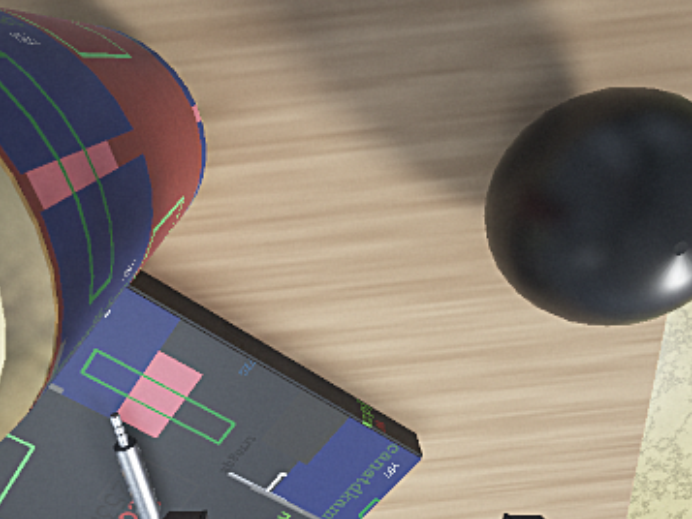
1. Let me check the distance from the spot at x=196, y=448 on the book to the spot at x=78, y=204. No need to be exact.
Around 15 centimetres.
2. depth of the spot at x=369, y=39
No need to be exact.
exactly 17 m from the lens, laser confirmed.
17 m can't be right. It looks like about 17 centimetres.
